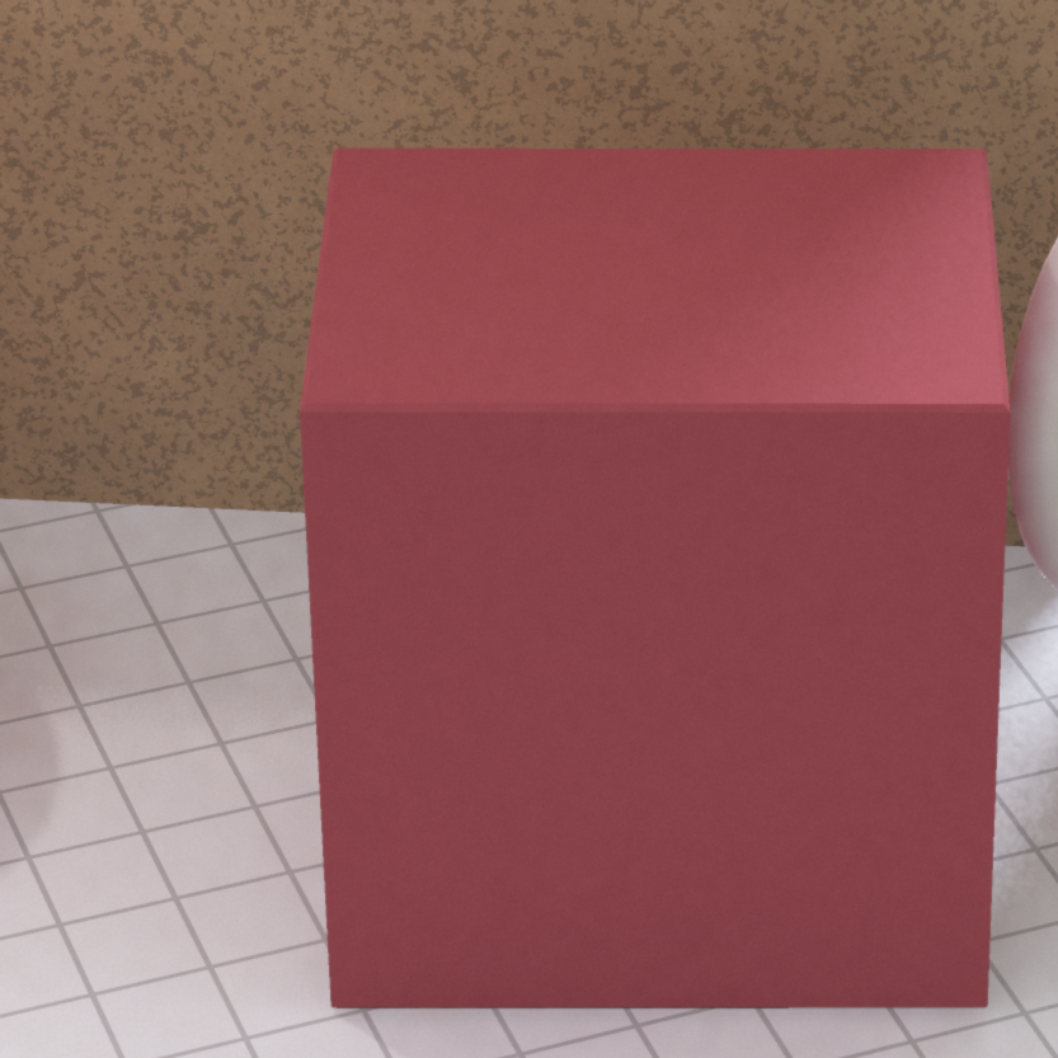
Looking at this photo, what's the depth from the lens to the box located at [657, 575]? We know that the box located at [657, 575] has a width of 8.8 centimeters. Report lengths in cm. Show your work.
True span: about 8.8 cm (from the question)
Edges: (309, 578), (1002, 578)
Span in the image = 1002 - 309 = 693 px
Focal length: about 5140 px
Depth = focal length * true span / span in the image = 5140 * 8.8 / 693 = 65.3 cm
